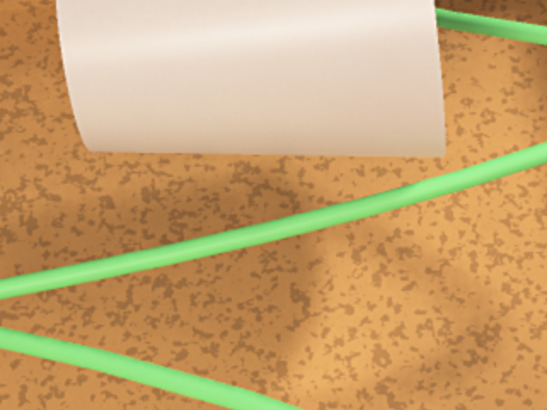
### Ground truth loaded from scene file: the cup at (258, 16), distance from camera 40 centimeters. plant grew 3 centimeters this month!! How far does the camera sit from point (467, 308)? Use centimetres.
47.5

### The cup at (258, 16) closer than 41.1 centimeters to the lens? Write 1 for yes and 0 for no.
1

